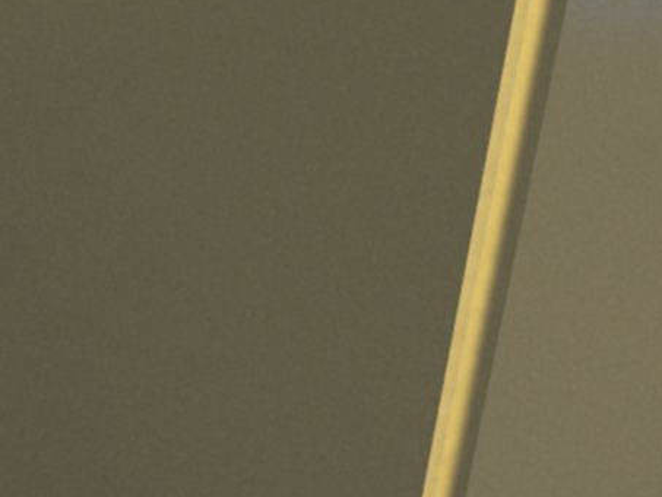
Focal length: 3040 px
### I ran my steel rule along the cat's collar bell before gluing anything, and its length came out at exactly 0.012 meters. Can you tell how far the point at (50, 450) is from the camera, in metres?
It's 0.496 meters away.

